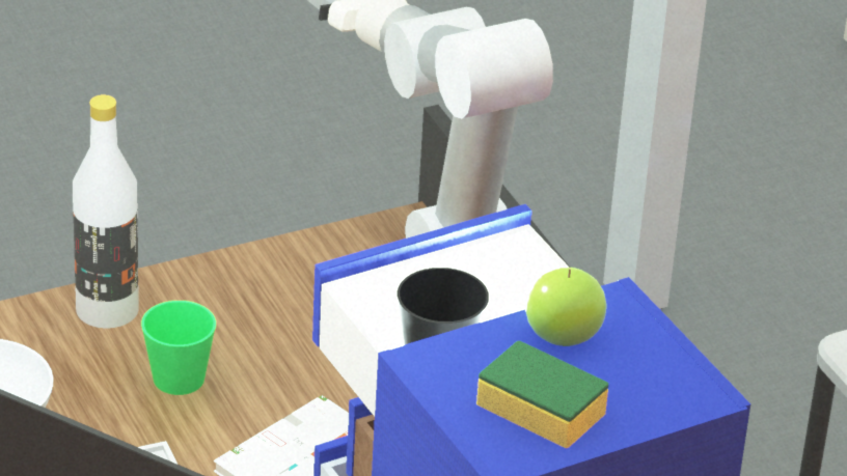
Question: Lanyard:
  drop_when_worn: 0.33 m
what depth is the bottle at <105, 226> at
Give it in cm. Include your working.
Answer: Real size ≈ 7.4 cm
Endpoints: (73, 212), (136, 210)
Size in the image = sqrt((136 - 73)^2 + (212 - 210)^2) = 63 px
Focal length ≈ 3070 px
Distance = focal length * real size / size in the image = 3070 * 7.4 / 63 = 360.6 cm
